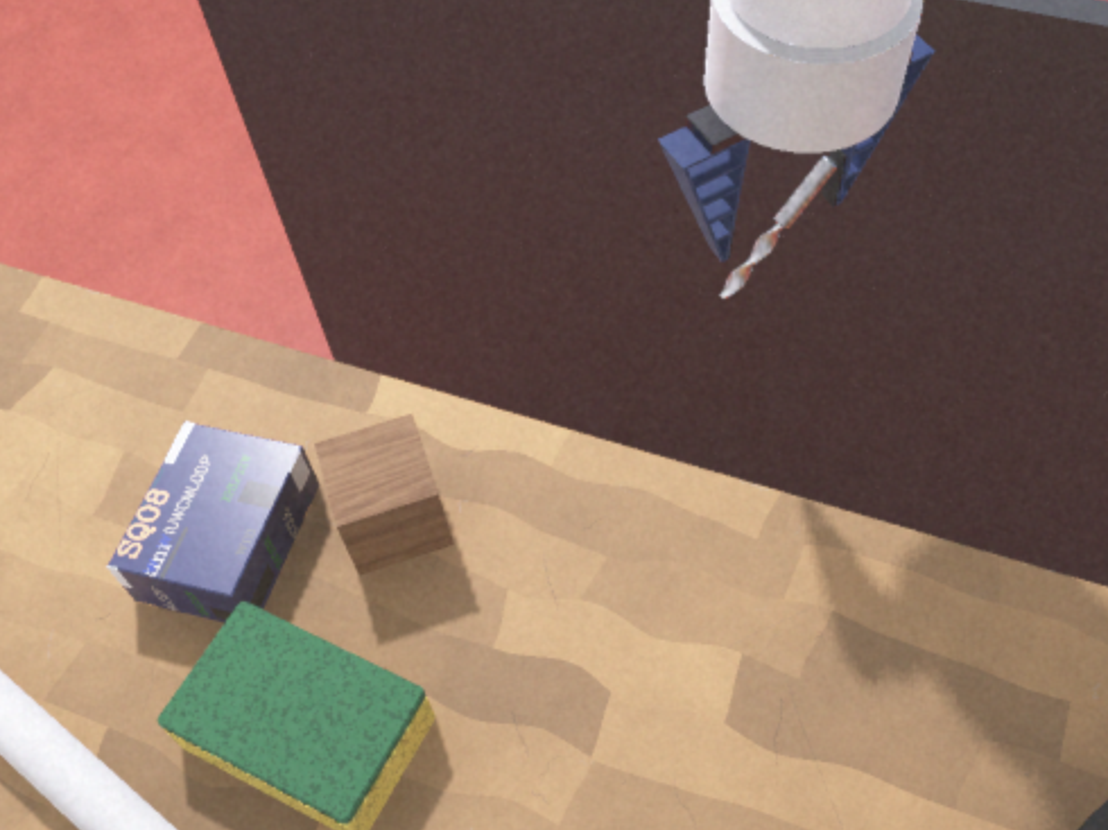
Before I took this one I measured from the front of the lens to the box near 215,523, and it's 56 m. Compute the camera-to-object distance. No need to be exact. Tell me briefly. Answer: About 56 cm, going by the photo. Is 56 m a typo?
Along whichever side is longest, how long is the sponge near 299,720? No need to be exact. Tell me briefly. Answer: Somewhere around 10 cm.
